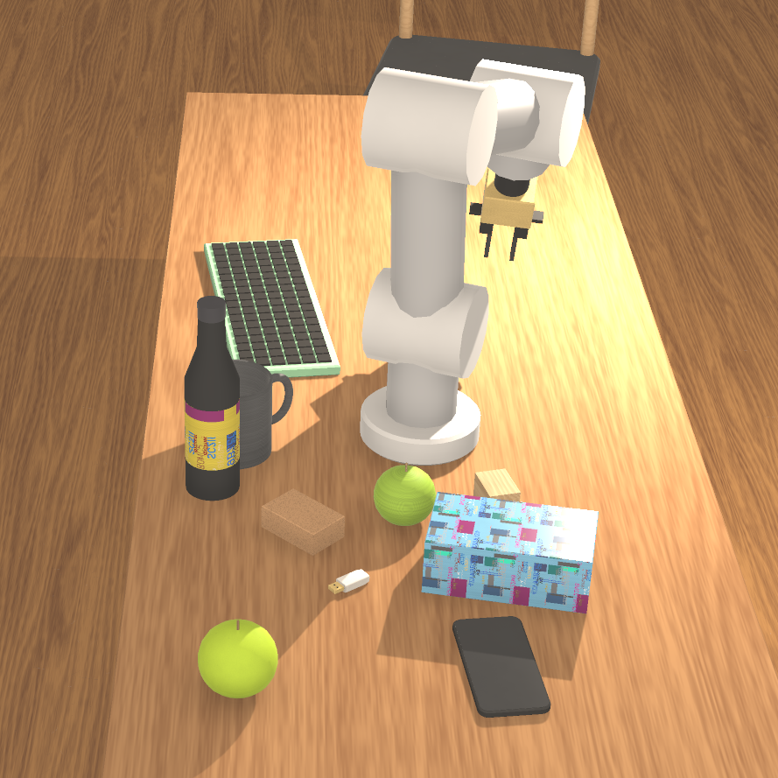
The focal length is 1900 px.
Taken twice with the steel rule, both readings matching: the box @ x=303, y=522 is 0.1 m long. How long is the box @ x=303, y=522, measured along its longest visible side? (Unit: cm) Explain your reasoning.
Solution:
Physical span = 10.0 cm (from the question)
There's nothing to calculate: the length is 10.0 cm.
